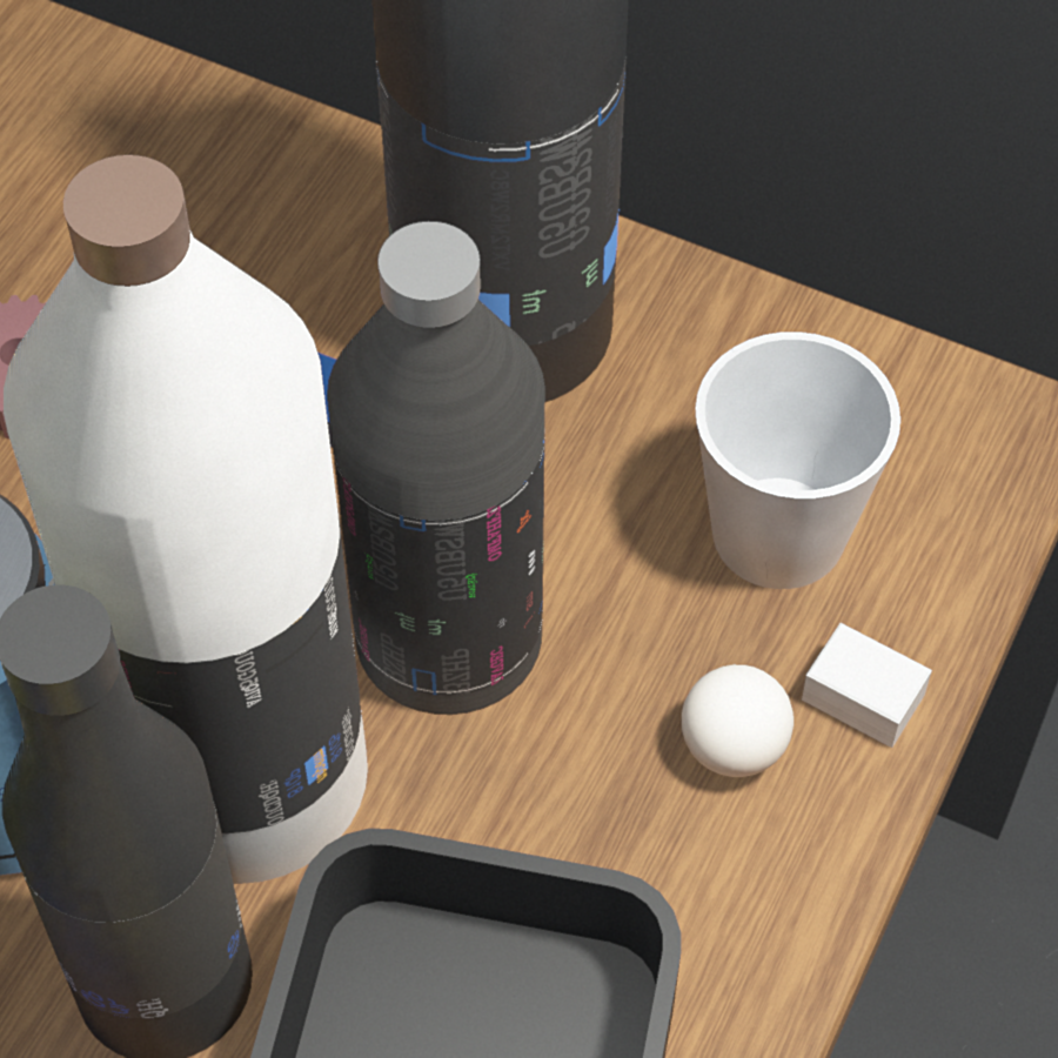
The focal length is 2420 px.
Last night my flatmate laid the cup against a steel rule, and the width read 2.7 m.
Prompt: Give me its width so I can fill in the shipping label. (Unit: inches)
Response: It looks closer to 2.7 inches, so I'd double-check that 2.7 m.

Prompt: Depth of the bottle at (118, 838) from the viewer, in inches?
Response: 26.9 inches

